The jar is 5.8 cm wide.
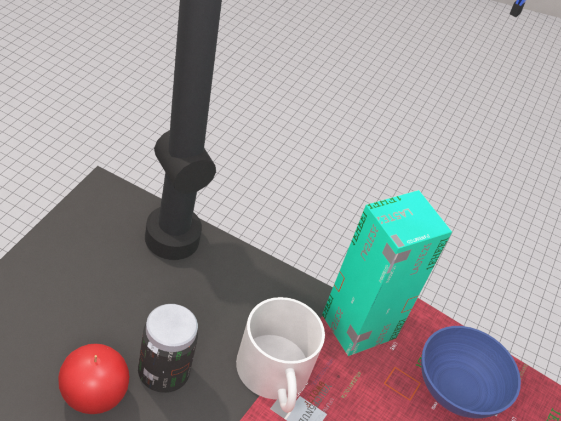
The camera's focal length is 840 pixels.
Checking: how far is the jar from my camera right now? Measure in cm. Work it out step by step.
Real span: about 5.8 cm (as stated)
Edge pixels: (141, 343), (194, 352)
Span in the image = sqrt((194 - 141)^2 + (352 - 343)^2) = 54 px
Distance = focal length * real span / span in the image = 840 * 5.8 / 54 = 90.2 cm
